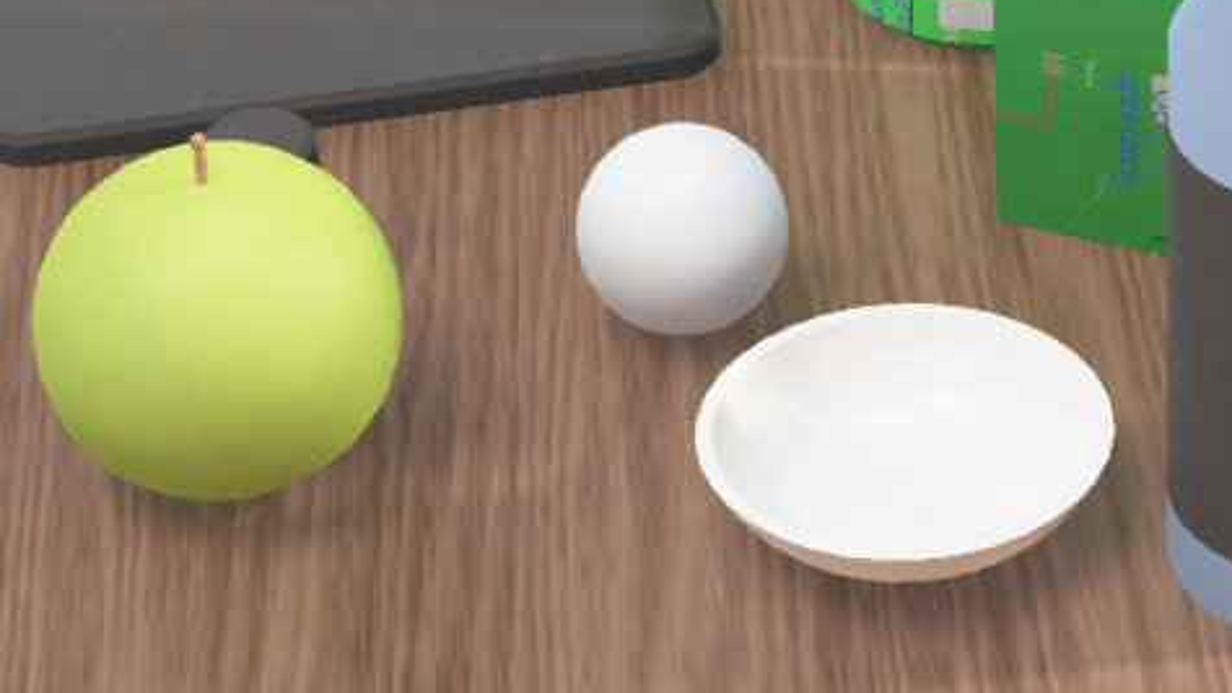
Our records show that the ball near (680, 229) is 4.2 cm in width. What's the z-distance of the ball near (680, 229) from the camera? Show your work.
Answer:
Real size ~ 4.2 cm (from the question)
Edge pixels: (577, 228), (787, 228)
Size in pixels = 787 - 577 = 210 px
Focal length ~ 5290 px
Depth = focal length * real size / size in pixels = 5290 * 4.2 / 210 = 105.8 cm
